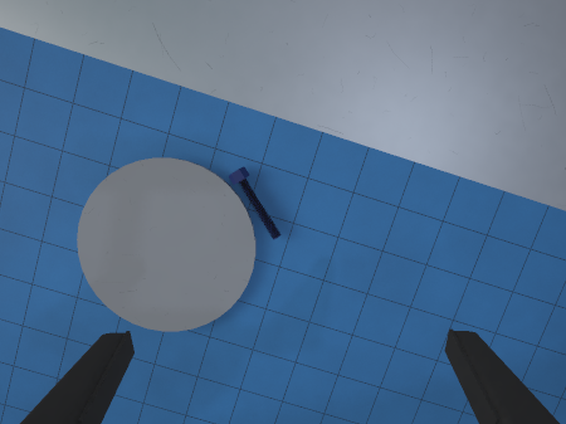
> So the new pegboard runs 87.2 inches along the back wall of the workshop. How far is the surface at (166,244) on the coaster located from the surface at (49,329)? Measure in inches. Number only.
3.7
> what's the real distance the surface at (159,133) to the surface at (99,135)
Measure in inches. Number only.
1.3
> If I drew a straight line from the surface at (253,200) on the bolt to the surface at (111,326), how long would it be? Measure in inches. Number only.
4.7
